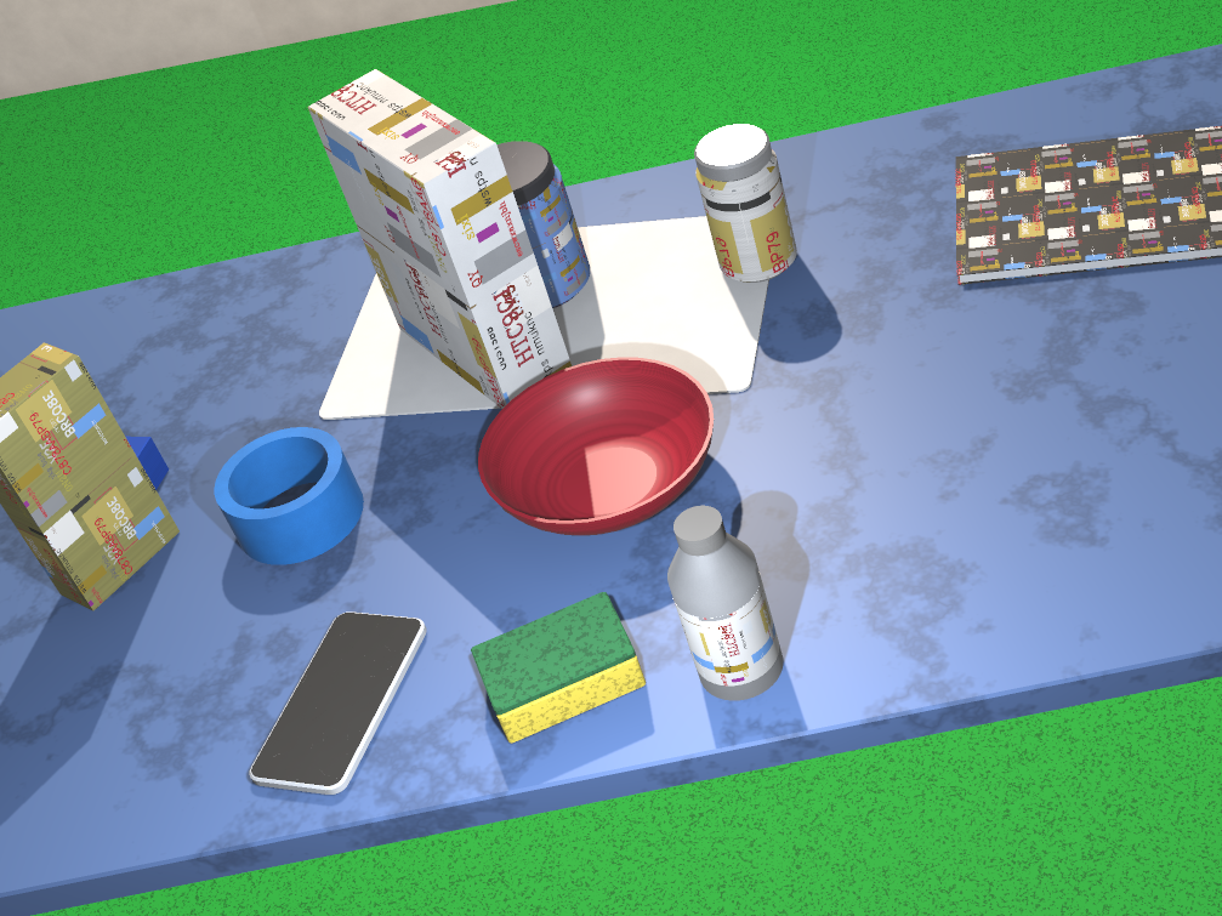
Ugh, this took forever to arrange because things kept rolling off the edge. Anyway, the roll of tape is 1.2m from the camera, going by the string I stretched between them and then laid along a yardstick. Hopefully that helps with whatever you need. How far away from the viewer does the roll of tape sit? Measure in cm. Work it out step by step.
Distance = 120.0 cm (your figure)
Answer: 120.0 cm
